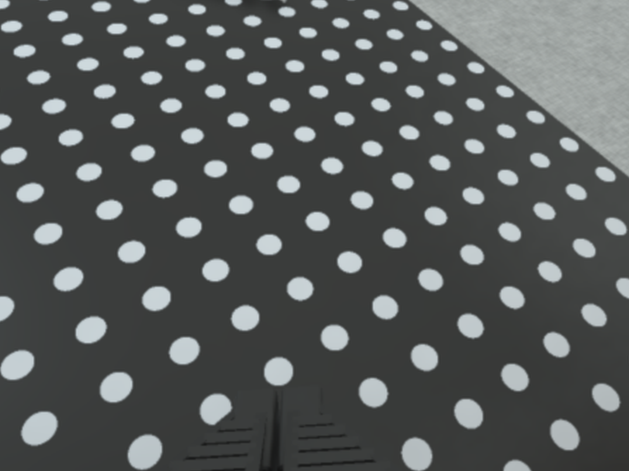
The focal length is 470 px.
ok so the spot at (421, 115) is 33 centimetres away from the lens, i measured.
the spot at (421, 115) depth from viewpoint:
33 centimetres
